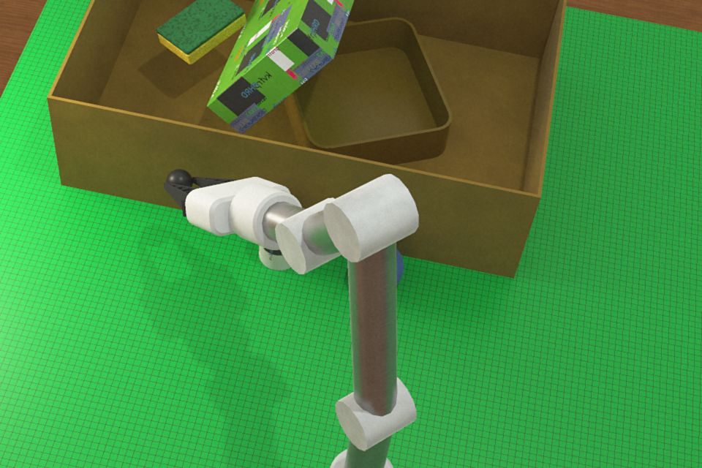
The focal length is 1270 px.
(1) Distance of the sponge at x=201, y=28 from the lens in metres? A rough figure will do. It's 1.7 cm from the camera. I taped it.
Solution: About 1.7 m, going by the photo. Is 1.7 cm a typo?
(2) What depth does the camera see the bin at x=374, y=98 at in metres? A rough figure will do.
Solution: approximately 1.8 m
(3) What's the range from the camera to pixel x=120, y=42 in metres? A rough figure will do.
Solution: approximately 1.8 m
